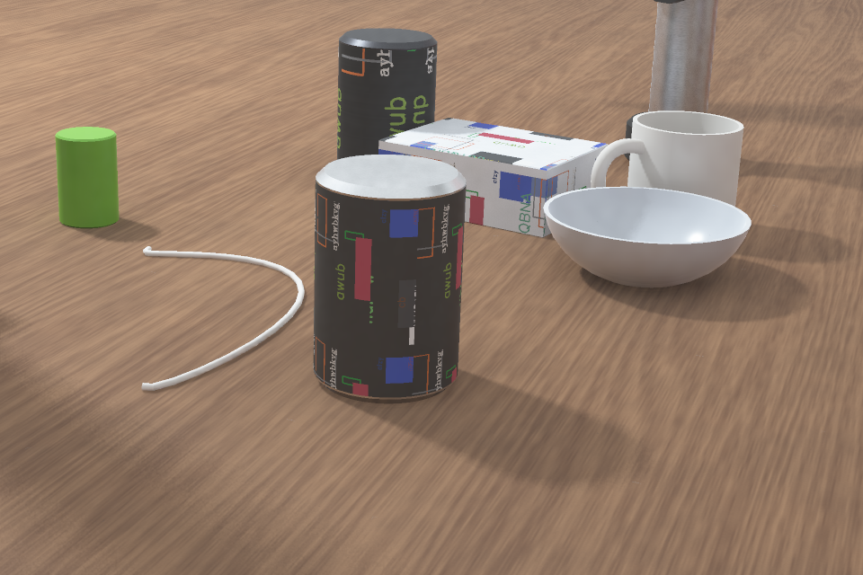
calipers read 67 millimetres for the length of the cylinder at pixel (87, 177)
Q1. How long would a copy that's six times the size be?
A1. 402 millimetres

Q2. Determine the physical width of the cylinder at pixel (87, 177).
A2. 38 millimetres

